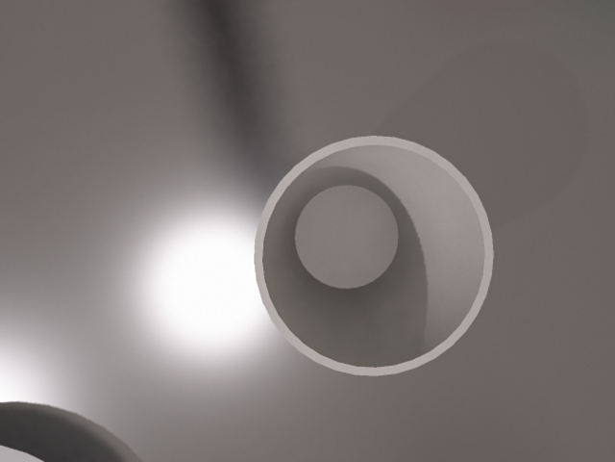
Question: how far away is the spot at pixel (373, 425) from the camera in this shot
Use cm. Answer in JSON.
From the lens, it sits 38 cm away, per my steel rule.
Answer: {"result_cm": 38}

